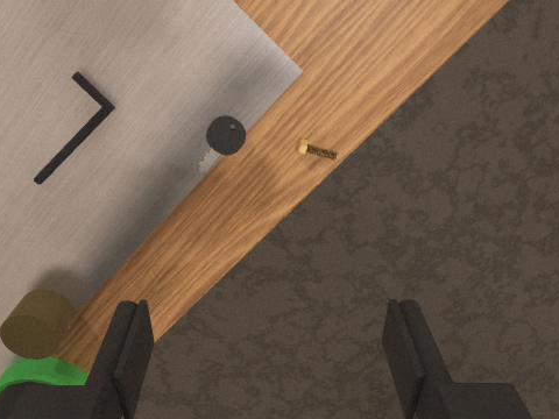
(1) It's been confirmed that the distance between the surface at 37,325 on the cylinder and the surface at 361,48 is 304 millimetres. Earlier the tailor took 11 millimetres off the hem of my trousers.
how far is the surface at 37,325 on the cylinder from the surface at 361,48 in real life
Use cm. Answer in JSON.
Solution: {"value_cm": 30.4}
